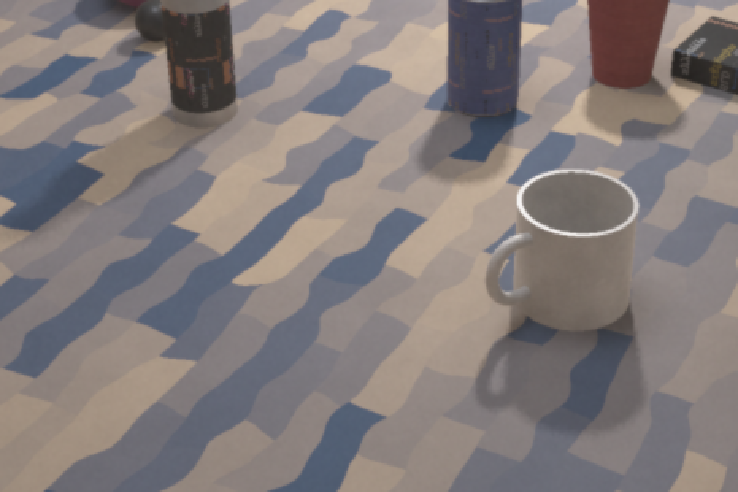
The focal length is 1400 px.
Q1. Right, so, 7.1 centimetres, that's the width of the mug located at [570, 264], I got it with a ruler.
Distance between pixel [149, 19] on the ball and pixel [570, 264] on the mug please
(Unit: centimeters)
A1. 43.3 cm.

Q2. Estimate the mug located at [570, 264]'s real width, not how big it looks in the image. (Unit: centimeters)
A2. 7.1 cm.

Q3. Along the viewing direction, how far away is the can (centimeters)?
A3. 91.3 cm.

